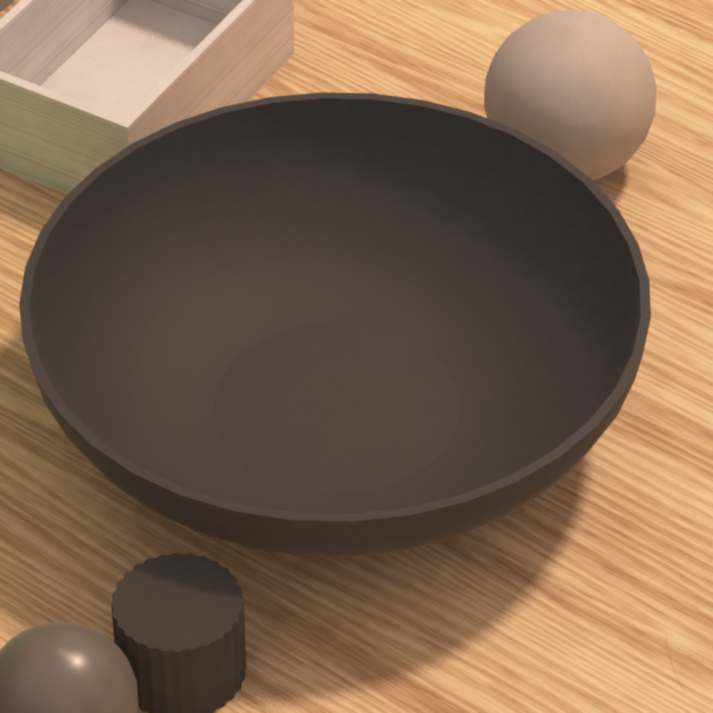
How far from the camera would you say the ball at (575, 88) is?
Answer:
103.6 centimetres
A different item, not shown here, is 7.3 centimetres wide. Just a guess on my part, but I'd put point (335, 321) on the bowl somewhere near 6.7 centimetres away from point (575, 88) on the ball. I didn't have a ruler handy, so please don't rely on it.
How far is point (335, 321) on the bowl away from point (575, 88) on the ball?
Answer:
10.8 centimetres
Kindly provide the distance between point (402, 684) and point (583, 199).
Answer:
17.2 centimetres
